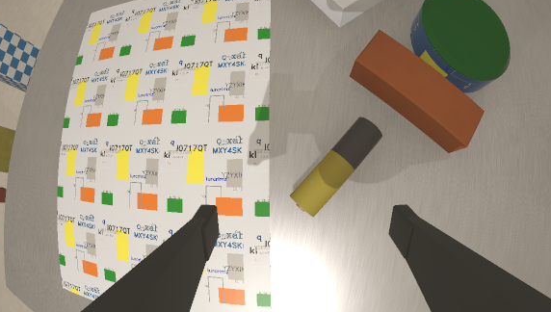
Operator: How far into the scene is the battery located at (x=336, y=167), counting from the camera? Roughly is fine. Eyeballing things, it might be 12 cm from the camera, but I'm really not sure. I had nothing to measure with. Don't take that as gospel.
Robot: 17 cm
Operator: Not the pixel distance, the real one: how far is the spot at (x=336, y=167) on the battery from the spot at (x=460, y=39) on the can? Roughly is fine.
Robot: 13 cm
